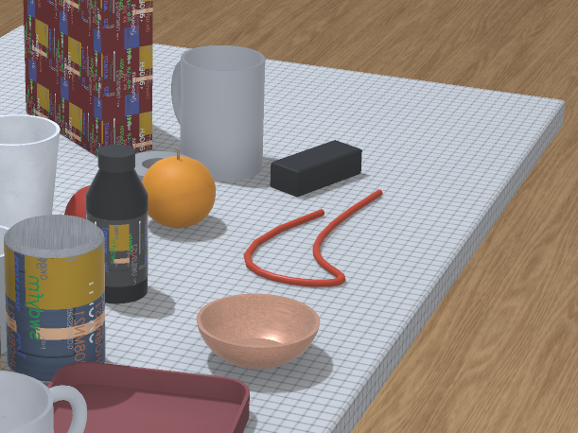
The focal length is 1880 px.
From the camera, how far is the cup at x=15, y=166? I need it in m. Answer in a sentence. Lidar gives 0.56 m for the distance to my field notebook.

The depth of the cup at x=15, y=166 is 1.56 m.

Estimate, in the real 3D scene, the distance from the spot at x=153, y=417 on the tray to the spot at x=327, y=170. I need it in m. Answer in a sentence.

Measured in 3D, the distance from the spot at x=153, y=417 on the tray to the spot at x=327, y=170 is 0.48 m.

